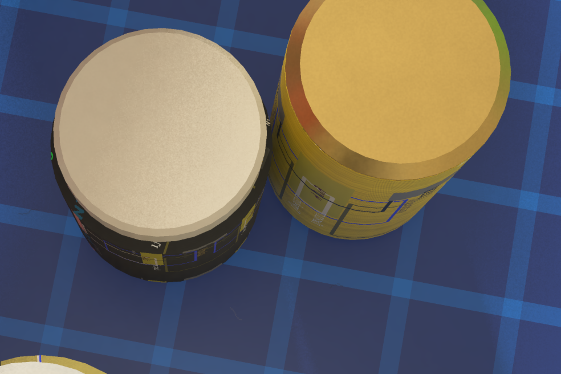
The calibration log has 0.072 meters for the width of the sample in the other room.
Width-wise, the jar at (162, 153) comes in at 0.07 meters.
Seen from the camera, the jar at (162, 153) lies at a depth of 0.402 meters.
